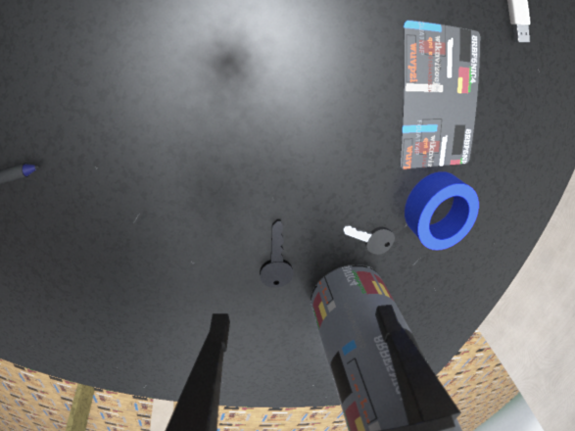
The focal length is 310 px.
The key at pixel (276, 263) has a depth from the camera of 7.5 inches.
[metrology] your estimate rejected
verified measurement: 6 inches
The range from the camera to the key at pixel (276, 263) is 6 inches.
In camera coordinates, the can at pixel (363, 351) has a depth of 4.5 inches.
